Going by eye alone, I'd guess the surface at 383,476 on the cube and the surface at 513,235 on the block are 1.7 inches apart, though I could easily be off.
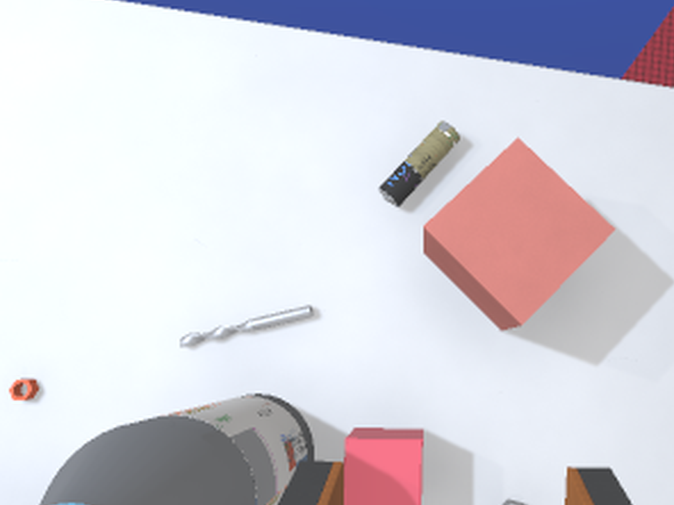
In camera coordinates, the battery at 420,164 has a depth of 10.4 inches.
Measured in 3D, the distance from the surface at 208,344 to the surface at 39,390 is 3.2 inches.
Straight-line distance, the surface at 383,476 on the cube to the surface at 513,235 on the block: 4.5 inches.
